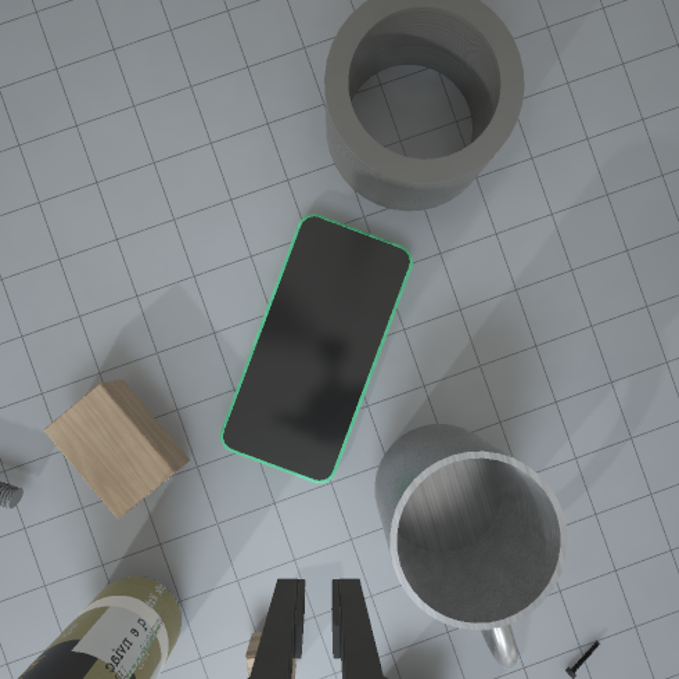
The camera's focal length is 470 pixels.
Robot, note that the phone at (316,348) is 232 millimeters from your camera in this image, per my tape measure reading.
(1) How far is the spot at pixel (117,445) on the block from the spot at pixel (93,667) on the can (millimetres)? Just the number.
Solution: 84
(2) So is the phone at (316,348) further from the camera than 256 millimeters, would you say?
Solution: No
